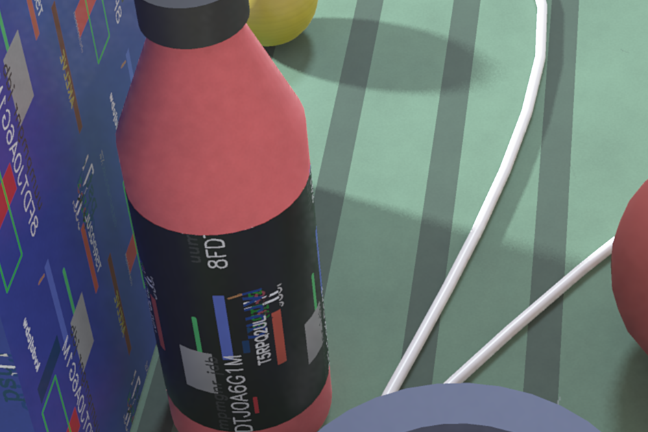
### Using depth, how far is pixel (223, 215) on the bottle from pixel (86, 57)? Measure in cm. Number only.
6.3

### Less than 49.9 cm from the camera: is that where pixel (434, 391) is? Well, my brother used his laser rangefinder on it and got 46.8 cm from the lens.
yep

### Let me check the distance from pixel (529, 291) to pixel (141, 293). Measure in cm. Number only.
13.5

